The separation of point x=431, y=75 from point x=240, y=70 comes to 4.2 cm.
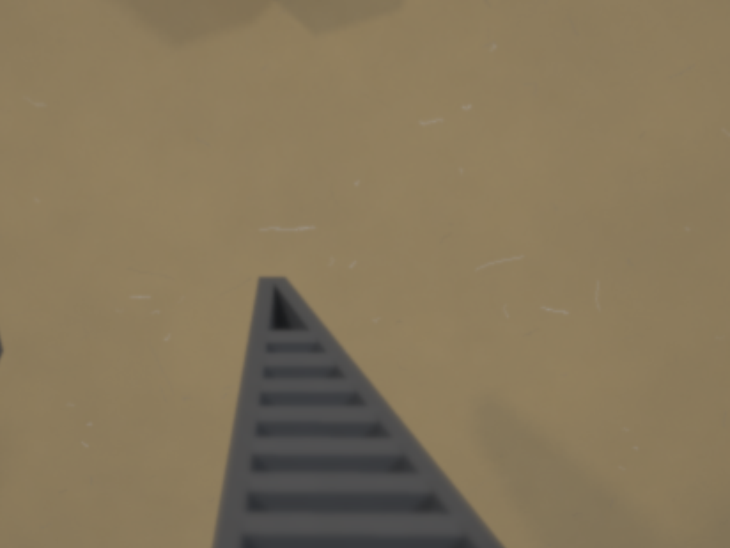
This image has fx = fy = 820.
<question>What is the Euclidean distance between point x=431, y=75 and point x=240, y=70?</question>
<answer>4.2 cm.</answer>
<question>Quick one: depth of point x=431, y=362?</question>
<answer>22.6 cm.</answer>
